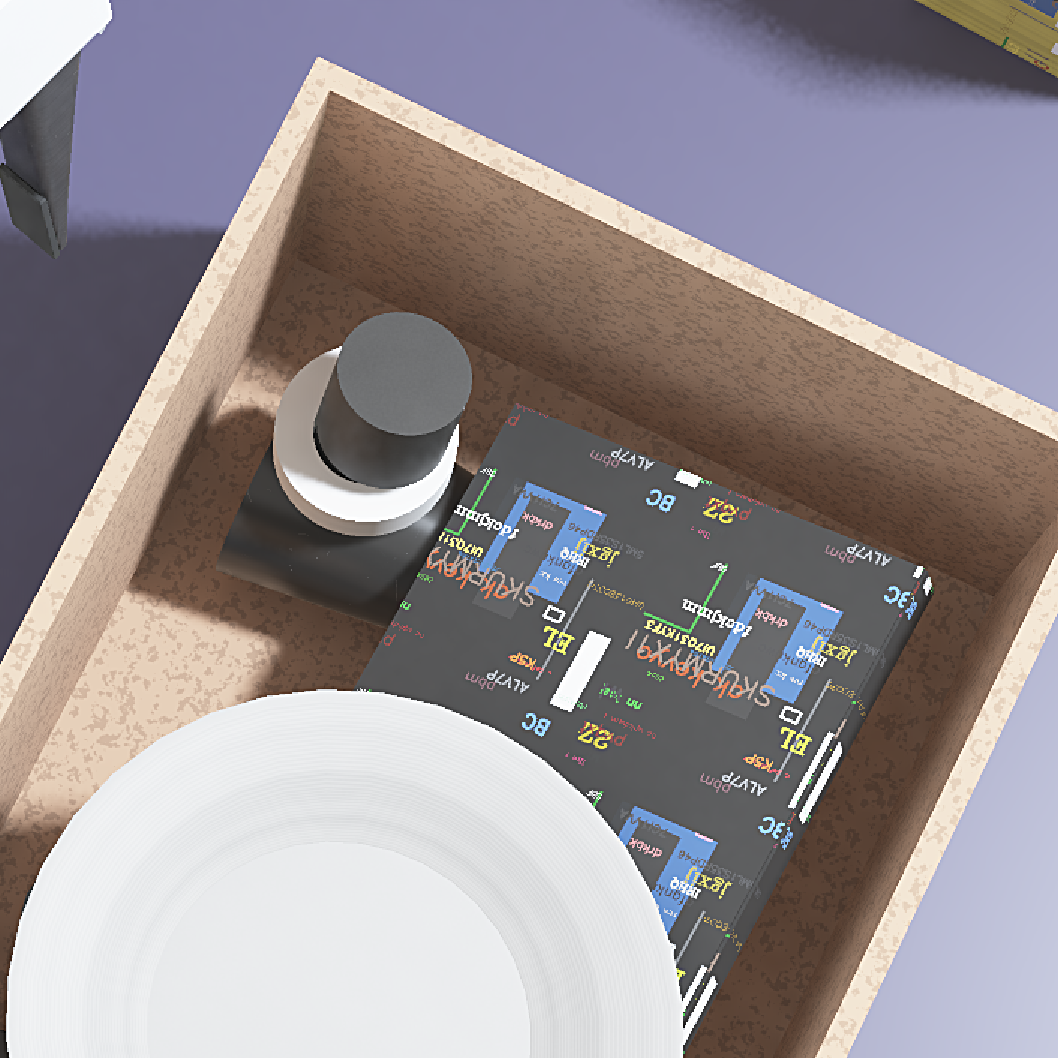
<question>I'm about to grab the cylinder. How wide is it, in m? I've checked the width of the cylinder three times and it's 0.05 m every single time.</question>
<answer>0.05</answer>
